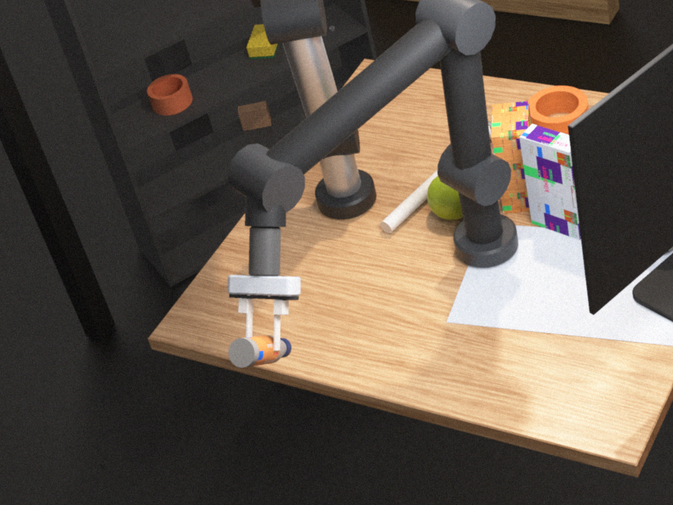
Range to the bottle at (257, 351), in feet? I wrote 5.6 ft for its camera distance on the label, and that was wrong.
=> 7 ft.
